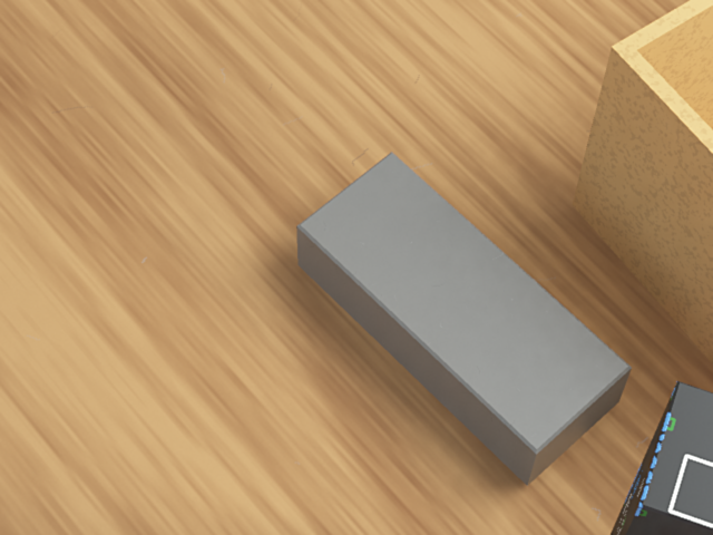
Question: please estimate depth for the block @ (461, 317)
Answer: 675 mm.

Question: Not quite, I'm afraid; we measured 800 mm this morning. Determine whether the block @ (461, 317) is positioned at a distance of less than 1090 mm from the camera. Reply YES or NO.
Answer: YES.

